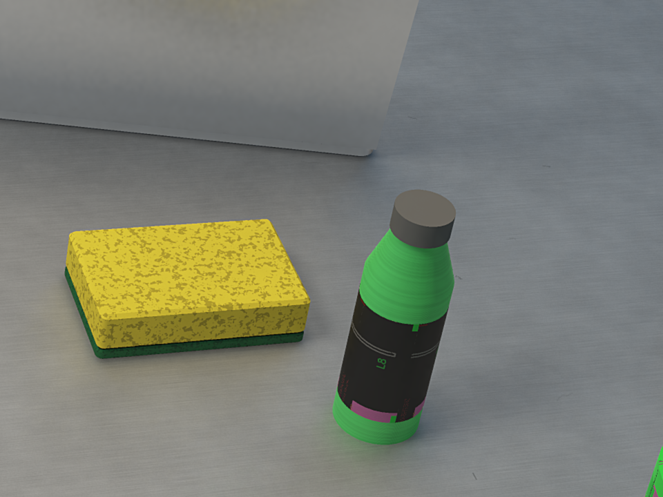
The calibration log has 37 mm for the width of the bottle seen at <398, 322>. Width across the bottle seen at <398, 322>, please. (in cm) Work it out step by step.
Real size ≈ 3.7 cm (your figure)
Answer: 3.7 cm
